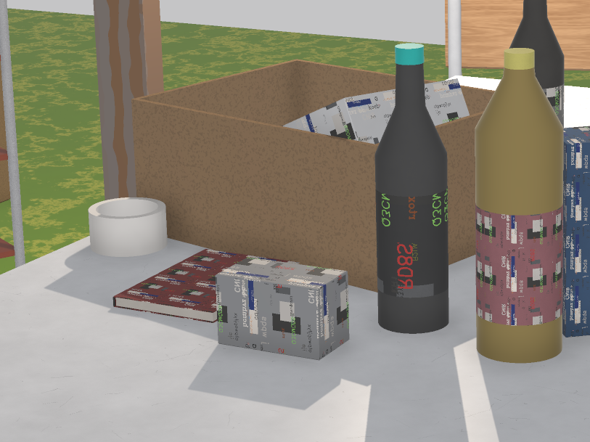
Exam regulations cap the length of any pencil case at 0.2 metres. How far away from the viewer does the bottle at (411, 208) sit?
approx. 1.92 metres
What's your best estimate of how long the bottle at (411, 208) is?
approx. 0.31 metres
